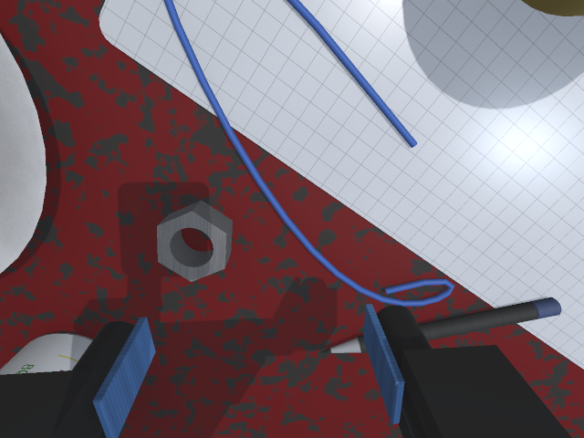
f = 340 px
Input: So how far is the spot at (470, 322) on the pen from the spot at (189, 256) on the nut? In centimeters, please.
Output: 15.2 cm
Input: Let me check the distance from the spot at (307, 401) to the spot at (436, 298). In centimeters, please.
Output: 10.5 cm
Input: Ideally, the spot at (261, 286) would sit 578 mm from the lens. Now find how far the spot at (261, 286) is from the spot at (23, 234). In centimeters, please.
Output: 11.4 cm
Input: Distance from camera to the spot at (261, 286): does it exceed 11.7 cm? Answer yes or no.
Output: Yes
